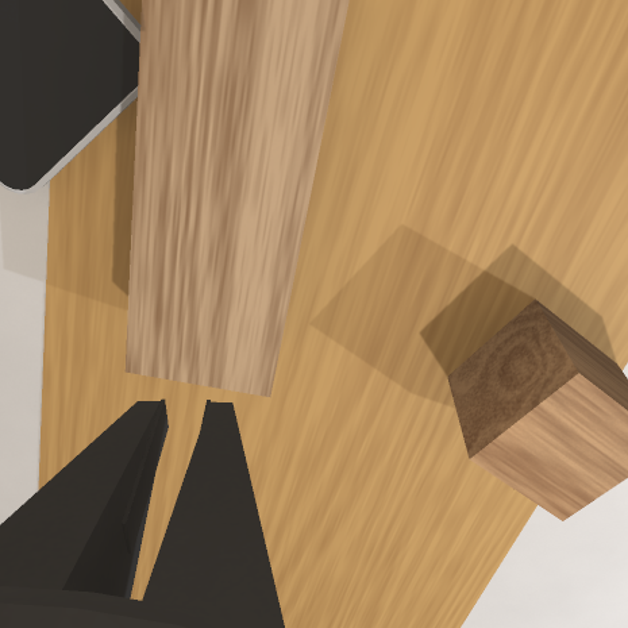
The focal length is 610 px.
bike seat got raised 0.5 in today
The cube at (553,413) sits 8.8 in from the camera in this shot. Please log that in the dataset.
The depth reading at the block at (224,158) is 7.5 in.
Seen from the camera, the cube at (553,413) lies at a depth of 8.8 in.
